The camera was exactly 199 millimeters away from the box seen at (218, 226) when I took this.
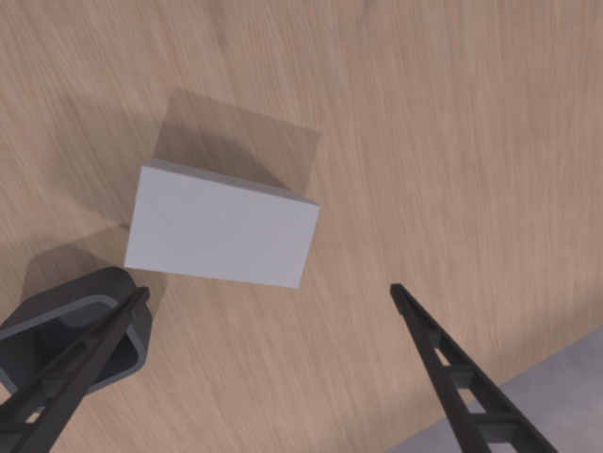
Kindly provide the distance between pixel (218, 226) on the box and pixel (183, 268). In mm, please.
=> 32
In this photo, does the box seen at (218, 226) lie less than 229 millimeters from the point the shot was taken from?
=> Yes.
